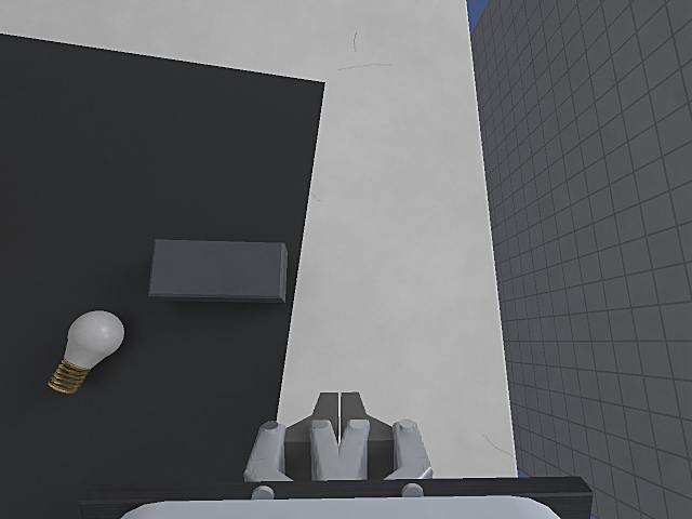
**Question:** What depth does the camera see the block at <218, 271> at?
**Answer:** about 20 centimetres

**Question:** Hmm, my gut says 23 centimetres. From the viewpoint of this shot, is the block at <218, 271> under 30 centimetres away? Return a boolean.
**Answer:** true

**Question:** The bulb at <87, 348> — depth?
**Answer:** about 19 centimetres

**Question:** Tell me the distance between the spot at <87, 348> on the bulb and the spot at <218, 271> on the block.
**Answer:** about 7 centimetres

